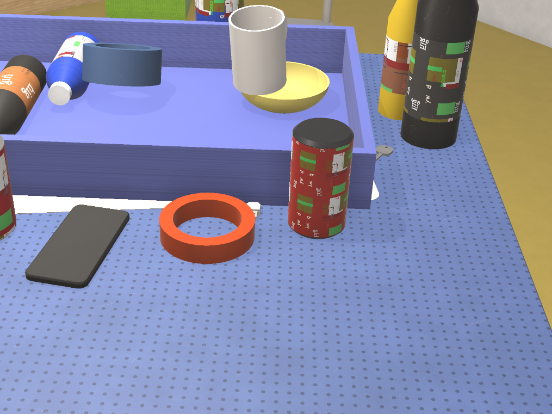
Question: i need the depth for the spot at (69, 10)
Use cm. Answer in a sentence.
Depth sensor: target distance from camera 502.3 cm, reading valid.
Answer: That's 502.3 centimetres.

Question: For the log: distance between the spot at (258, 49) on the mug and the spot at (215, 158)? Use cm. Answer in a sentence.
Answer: I get 26.2 centimetres.

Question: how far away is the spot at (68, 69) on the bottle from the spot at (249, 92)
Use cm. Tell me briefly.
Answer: 31.1 centimetres

